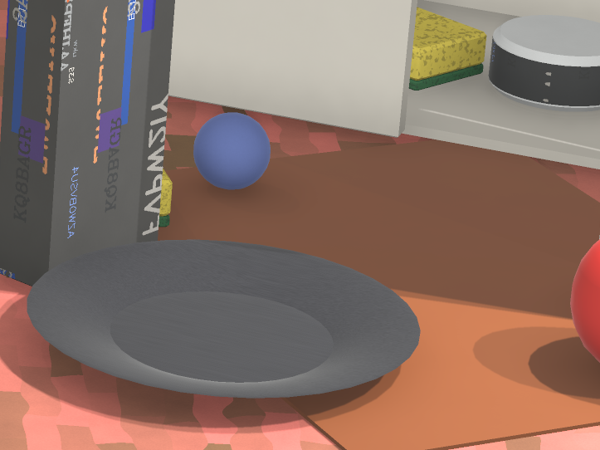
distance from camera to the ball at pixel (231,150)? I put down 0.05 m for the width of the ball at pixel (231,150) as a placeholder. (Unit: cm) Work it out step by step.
Real size ~ 4.2 cm
Edge pixels: (193, 151), (270, 151)
Apparent size = 270 - 193 = 77 px
Focal length ~ 3430 px
Depth = focal length * real size / apparent size = 3430 * 4.2 / 77 = 187.1 cm
